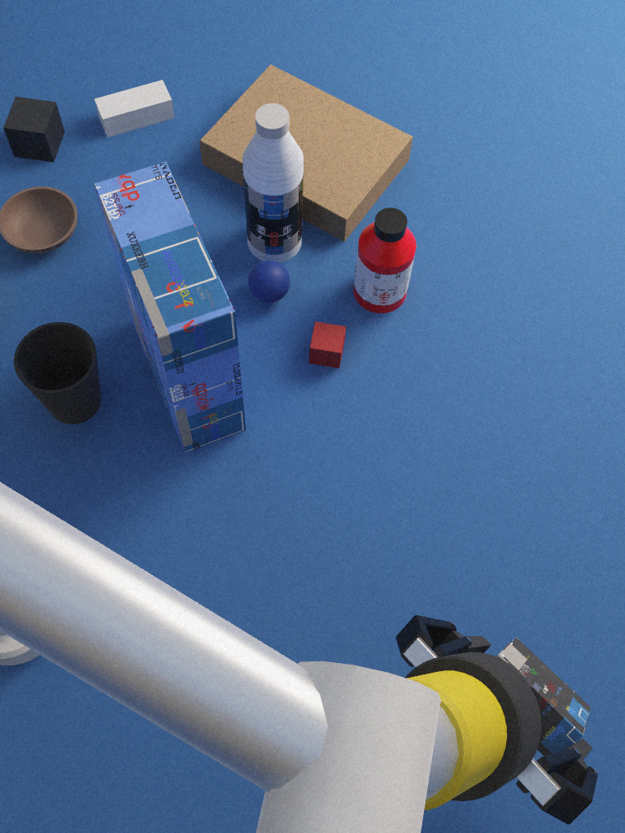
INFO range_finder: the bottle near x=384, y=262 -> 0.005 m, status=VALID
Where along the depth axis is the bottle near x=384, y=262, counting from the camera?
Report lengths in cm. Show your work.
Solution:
0.005 m can't be right, so I'll go by the picture.
Actual size ≈ 5.4 cm
Opposite edges: (356, 256), (412, 264)
Size in pixels = √((412 − 356)² + (264 − 256)²) = 57 px
Focal length ≈ 940 px
Distance from the camera = focal length × actual size / size in pixels = 940 × 5.4 / 57 = 89.1 cm
